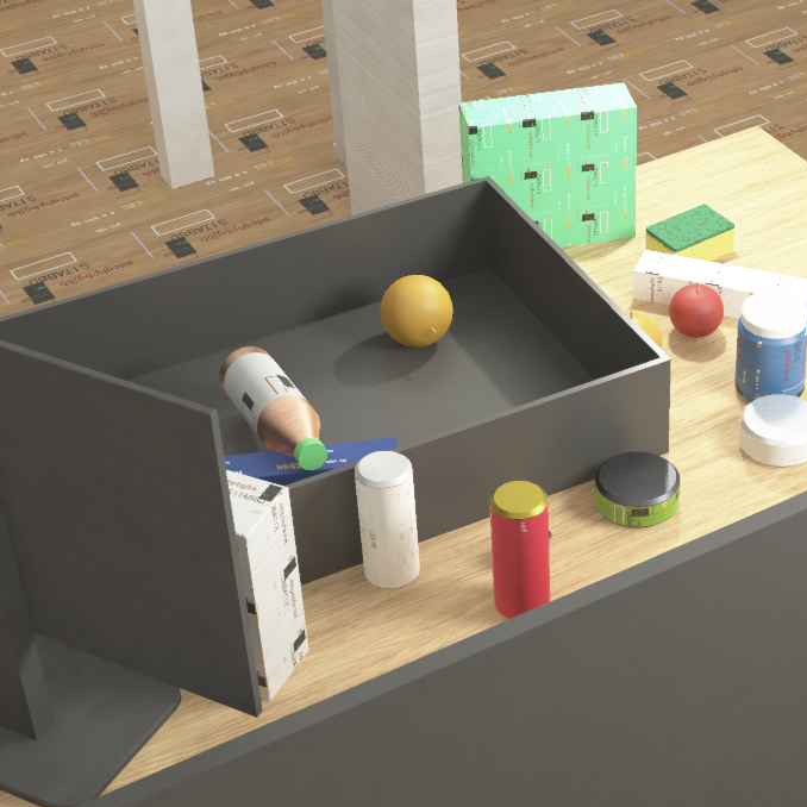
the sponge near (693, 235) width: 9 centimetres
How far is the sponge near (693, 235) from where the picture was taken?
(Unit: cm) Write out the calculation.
Real size ≈ 9.0 cm (as stated)
Endpoints: (656, 223), (733, 237)
Size in the image = √((733 - 656)² + (237 - 223)²) = 78 px
Focal length ≈ 2050 px
Depth = focal length · real size / size in the image = 2050 · 9.0 / 78 = 236.5 cm
